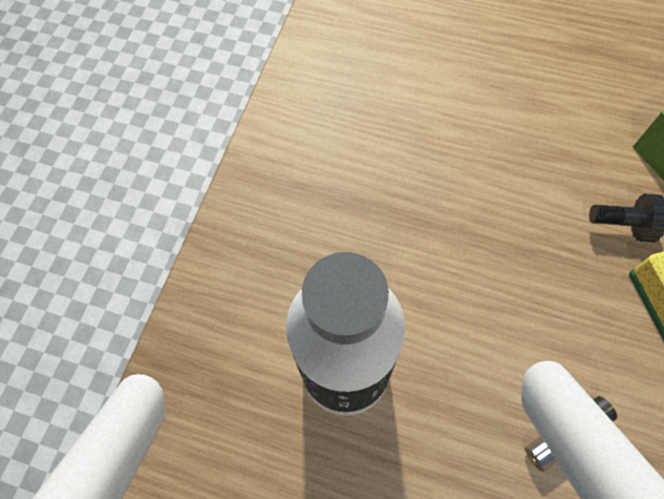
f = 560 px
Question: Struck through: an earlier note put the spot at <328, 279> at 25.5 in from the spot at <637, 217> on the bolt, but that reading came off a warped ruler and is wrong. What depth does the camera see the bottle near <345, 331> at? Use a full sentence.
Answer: The bottle near <345, 331> has a depth from the camera of 7.3 in.

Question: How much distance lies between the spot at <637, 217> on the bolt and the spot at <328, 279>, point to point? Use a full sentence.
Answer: Measured in 3D, the distance from the spot at <637, 217> on the bolt to the spot at <328, 279> is 9 in.

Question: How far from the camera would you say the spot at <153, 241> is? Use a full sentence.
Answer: The spot at <153, 241> sits 42.9 in from the camera.

